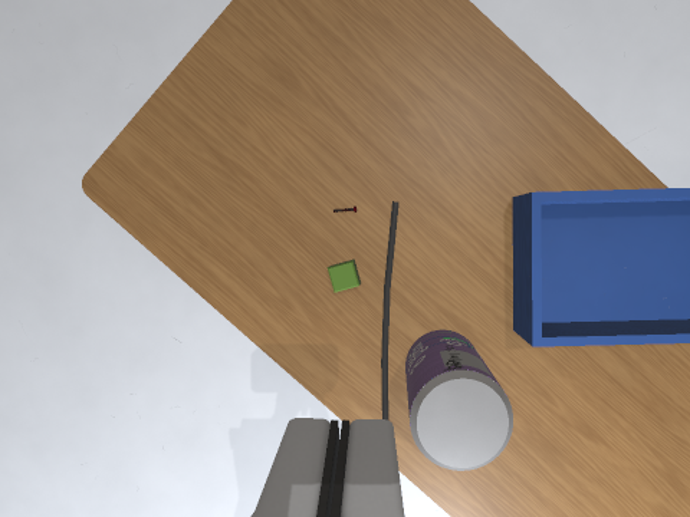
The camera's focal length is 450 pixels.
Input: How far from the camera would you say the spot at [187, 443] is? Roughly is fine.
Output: 17 inches
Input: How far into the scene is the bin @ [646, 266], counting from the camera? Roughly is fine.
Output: 15 inches
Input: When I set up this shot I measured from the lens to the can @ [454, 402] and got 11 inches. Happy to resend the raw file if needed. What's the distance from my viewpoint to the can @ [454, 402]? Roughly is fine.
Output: 11 inches
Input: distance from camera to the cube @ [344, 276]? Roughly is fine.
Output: 15 inches
